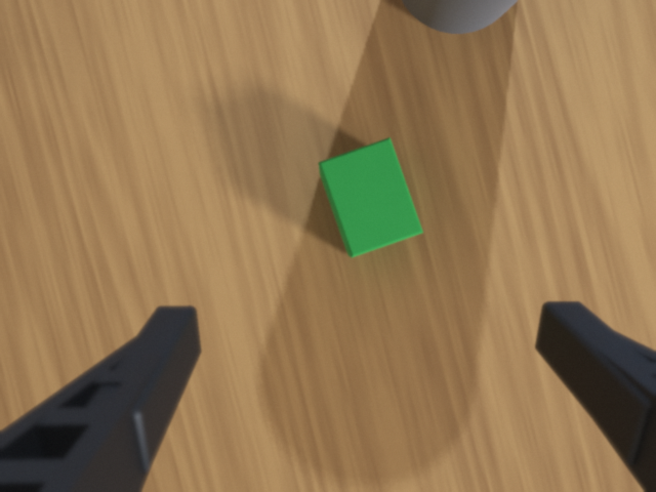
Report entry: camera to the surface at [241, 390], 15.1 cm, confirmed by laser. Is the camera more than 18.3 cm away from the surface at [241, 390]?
nope
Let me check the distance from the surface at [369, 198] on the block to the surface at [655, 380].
8.5 cm
